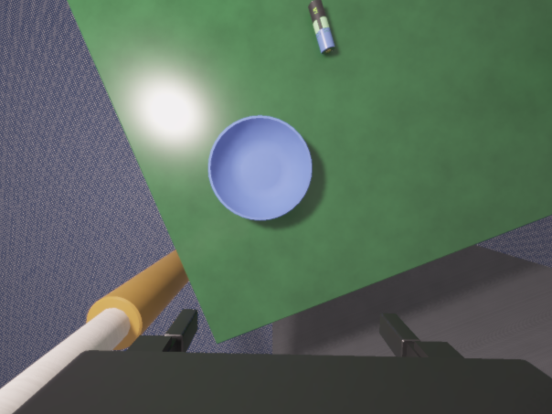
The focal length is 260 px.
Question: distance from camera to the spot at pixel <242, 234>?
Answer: 0.43 m

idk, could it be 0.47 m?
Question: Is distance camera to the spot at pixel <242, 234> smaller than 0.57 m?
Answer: Yes

